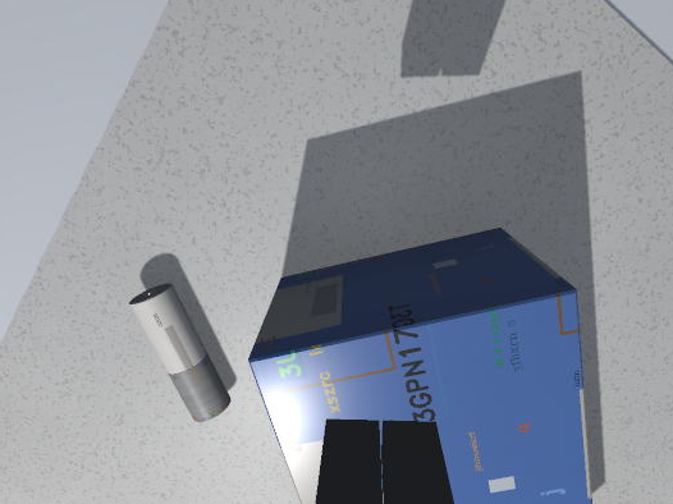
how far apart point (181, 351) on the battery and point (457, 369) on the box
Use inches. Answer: 5.3 in
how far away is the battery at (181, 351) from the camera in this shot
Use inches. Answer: 8.5 in
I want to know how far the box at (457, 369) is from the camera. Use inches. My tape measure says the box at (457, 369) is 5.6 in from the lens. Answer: 5.6 in
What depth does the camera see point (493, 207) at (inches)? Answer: 8 in
